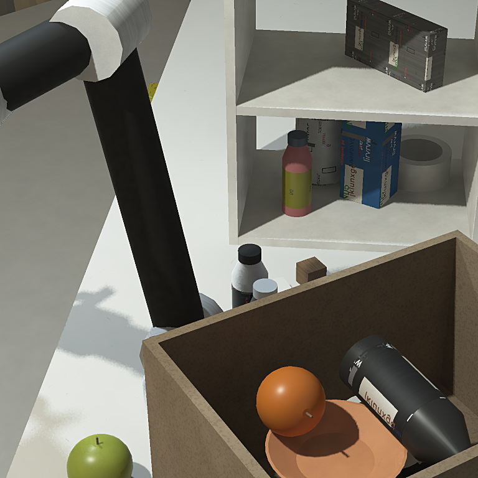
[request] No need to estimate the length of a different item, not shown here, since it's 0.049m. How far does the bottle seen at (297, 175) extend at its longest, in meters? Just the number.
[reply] 0.135
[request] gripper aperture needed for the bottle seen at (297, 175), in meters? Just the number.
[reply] 0.044
